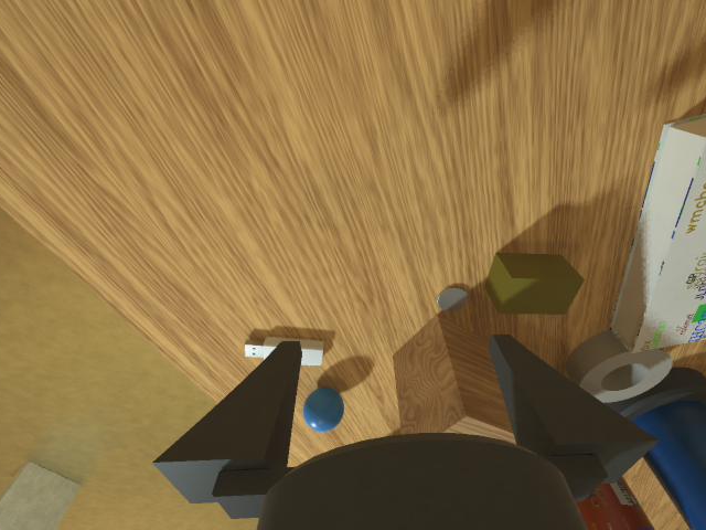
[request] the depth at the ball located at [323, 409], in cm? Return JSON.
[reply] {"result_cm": 22.4}
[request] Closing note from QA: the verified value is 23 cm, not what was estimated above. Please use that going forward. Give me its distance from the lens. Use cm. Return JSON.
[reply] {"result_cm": 23}
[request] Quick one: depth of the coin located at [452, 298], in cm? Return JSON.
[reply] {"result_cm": 19.7}
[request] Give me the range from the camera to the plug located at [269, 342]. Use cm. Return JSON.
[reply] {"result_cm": 21.5}
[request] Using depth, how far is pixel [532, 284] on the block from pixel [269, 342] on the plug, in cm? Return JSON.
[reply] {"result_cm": 16.2}
